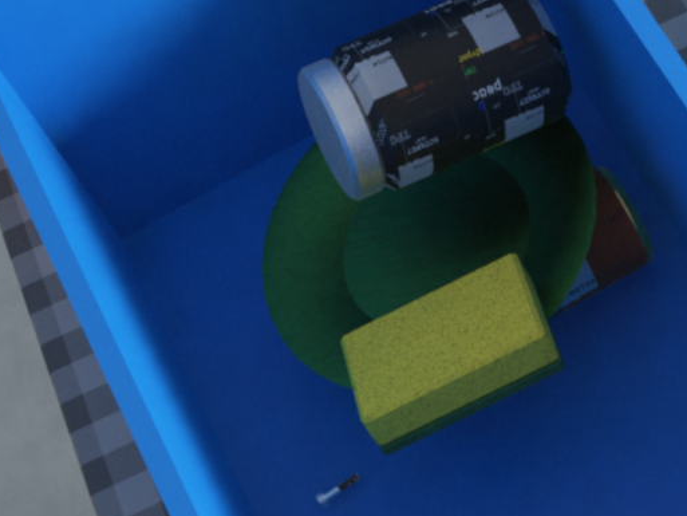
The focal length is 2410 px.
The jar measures 0.068 m across.
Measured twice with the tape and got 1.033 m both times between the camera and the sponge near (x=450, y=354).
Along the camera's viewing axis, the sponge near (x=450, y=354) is 1.033 m out.
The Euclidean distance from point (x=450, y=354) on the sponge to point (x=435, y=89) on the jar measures 0.116 m.
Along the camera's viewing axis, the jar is 1.056 m out.
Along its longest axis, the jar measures 0.118 m.
